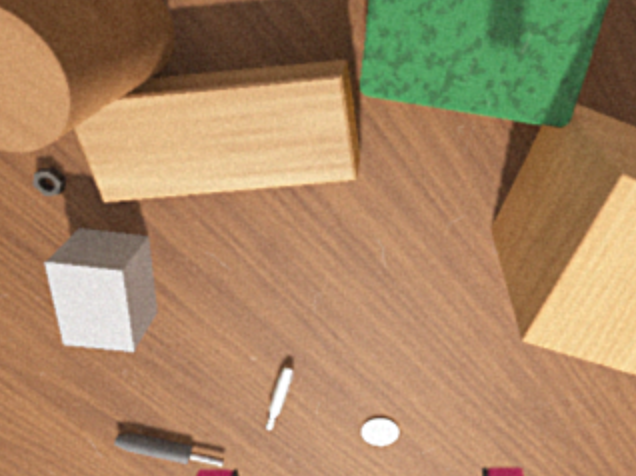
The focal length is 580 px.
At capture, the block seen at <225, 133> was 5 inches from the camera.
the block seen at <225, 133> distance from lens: 5 inches
